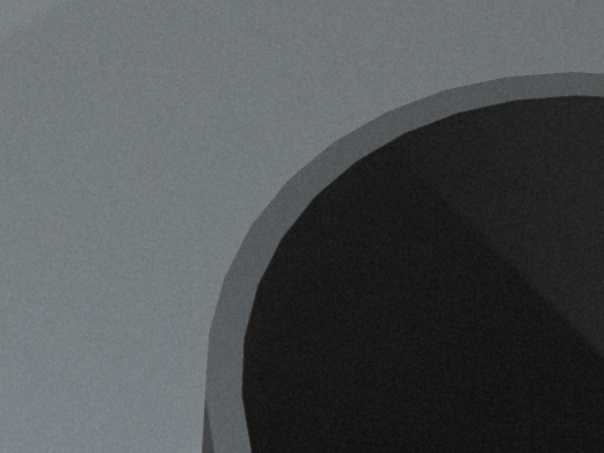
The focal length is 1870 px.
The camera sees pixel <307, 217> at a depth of 17 centimeters.
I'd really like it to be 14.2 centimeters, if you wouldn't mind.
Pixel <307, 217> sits 17 centimeters from the camera.
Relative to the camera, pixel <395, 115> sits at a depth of 17.6 centimeters.
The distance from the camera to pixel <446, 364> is 21.1 centimeters.
